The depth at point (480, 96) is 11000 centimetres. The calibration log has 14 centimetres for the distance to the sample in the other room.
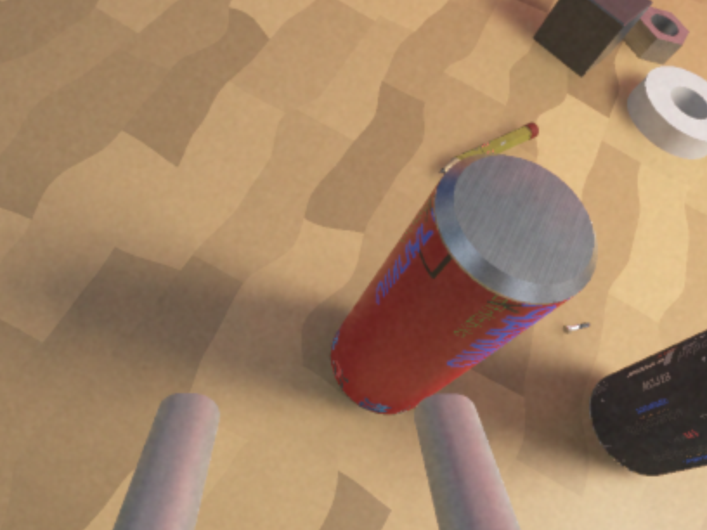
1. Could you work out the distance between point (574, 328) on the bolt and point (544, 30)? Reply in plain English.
Roughly 24 centimetres in a straight line.
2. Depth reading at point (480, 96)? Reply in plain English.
That 11000 centimetres doesn't fit this picture. I'd estimate 40.3 centimetres.
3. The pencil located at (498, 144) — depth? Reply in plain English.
It's roughly 37 centimetres from the lens.
